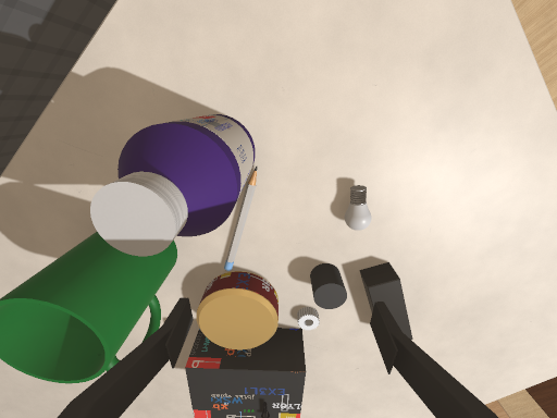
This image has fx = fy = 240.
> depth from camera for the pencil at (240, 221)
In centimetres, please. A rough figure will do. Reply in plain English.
The pencil at (240, 221) sits 23 centimetres from the camera.
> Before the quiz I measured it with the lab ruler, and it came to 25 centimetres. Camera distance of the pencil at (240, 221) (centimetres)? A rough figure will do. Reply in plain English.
The camera sees the pencil at (240, 221) at a depth of 25 centimetres.
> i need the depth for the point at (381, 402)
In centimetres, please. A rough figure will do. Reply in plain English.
The distance from the camera to the point at (381, 402) is 39 centimetres.
